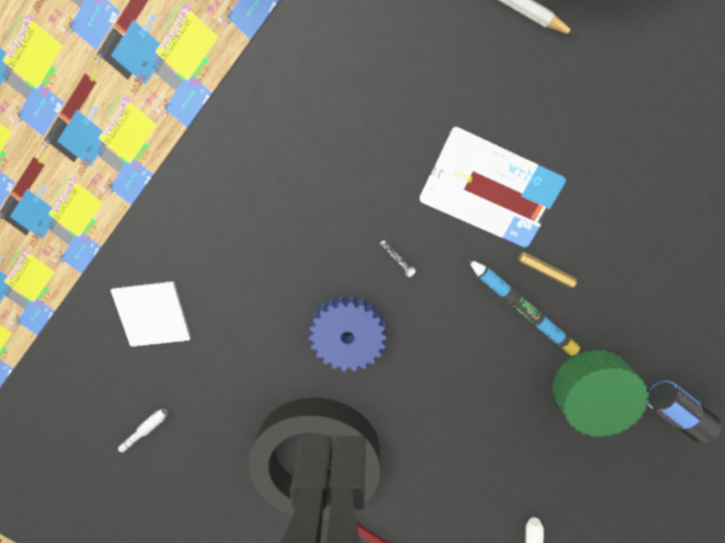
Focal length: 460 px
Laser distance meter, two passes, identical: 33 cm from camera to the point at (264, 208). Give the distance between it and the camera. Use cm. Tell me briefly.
33 cm, as you mentioned.
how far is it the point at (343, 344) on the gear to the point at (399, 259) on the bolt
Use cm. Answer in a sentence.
It comes to 7.8 cm.
